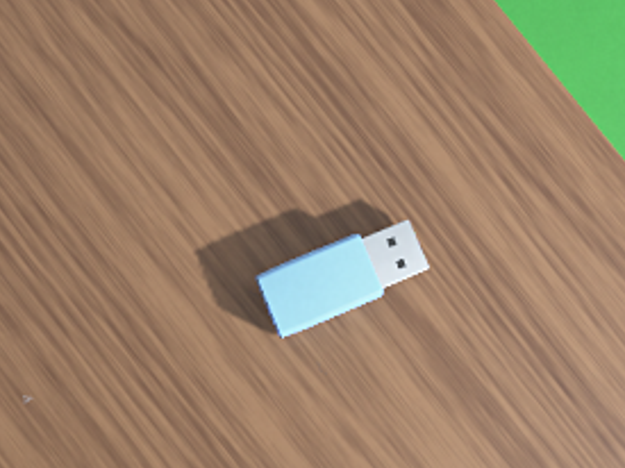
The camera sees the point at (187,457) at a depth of 25.3 cm.
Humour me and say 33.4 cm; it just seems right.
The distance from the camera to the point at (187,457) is 25.3 cm.
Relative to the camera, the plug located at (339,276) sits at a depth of 25.2 cm.
